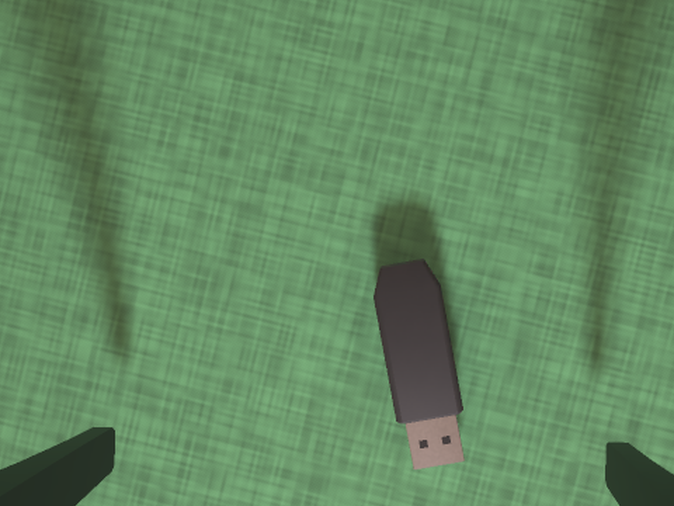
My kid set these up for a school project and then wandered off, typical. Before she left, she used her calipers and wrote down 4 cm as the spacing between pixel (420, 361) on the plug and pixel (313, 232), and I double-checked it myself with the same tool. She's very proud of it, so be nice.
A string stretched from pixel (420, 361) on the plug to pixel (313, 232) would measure 4 cm.
